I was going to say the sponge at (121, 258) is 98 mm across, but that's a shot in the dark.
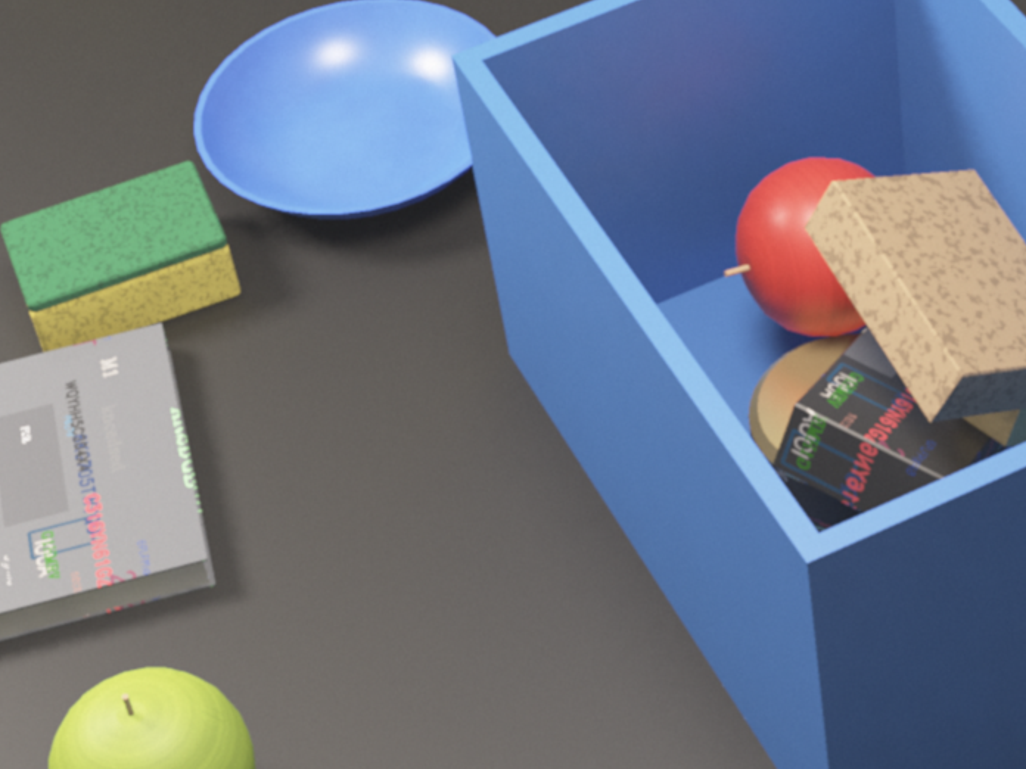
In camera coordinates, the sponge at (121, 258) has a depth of 1309 mm.
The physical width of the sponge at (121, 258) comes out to 91 mm.
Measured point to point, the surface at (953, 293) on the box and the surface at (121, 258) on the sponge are 404 mm apart.
